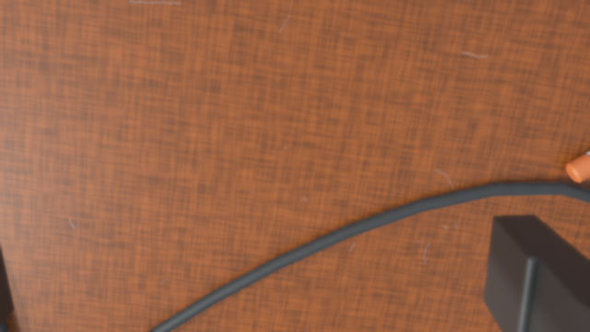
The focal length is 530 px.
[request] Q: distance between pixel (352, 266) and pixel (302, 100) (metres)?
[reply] about 0.07 m
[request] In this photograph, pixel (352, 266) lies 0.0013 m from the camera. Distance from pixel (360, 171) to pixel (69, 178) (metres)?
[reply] about 0.11 m
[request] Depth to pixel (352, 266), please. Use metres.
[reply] It looks closer to 0.213 m, so I'd double-check that 0.0013 m.
